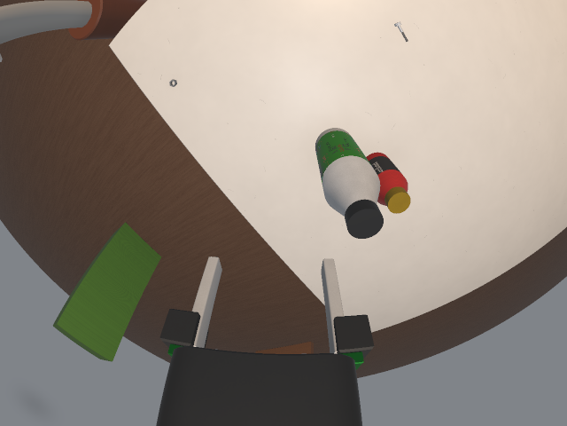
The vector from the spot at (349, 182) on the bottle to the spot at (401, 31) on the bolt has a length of 23 centimetres.
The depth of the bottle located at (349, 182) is 19 centimetres.
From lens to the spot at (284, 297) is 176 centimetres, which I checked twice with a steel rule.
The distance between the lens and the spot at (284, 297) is 176 centimetres.
